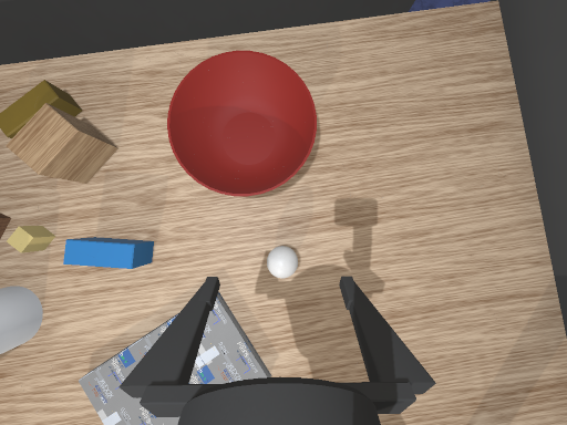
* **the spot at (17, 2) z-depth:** 38 cm.
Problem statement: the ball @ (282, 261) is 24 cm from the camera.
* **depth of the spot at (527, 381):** 28 cm.
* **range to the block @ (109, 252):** 24 cm.
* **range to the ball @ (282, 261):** 24 cm.
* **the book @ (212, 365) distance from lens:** 26 cm.
